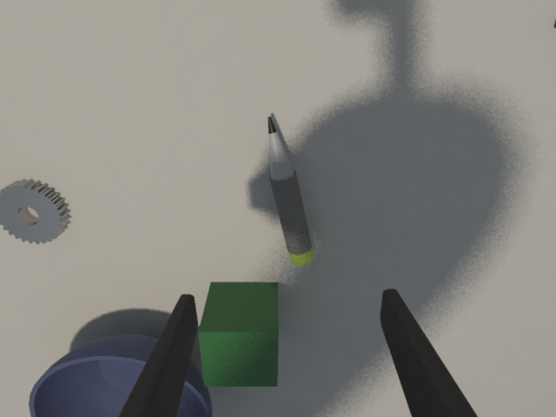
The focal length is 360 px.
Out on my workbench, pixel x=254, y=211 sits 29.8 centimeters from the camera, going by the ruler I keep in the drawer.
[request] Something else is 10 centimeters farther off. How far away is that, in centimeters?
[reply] 39.8 centimeters
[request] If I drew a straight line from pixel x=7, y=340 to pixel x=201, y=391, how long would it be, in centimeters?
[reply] 20.8 centimeters
